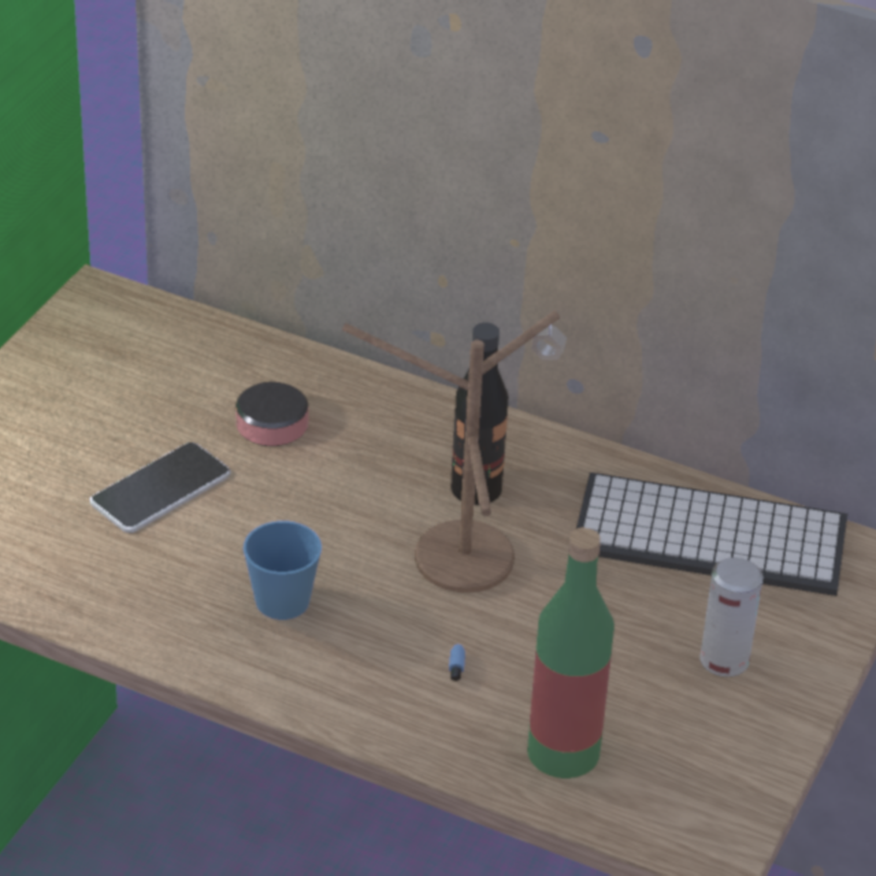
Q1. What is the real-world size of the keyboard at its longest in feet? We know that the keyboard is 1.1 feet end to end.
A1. 1.1

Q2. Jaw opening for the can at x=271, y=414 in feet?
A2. 0.3

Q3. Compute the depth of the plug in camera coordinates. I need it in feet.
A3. 10.3

